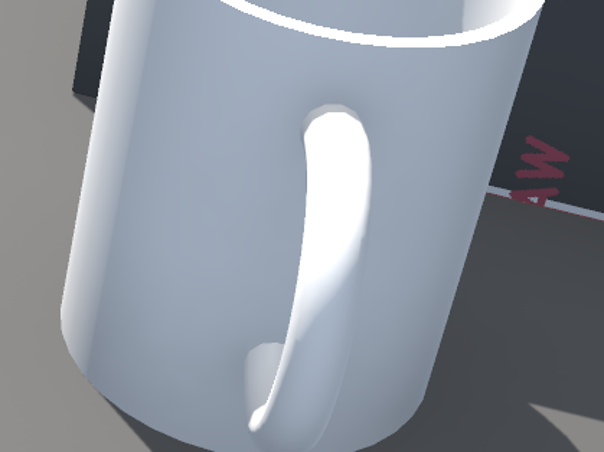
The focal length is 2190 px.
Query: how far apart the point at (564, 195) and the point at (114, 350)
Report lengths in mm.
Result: Just about 125 millimeters.
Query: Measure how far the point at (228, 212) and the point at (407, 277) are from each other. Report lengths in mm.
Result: Around 34 millimeters.
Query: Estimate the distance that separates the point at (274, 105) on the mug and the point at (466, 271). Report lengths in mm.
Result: ~111 millimeters
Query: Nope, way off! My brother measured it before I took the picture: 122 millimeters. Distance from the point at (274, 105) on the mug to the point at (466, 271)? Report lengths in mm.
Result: It's 122 millimeters, as stated.
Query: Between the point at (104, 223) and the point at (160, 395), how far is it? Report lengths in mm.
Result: It comes to 34 millimeters.
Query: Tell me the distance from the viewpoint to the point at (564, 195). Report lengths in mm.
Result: The depth is 511 millimeters.
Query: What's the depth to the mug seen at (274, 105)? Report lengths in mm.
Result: The depth is 375 millimeters.
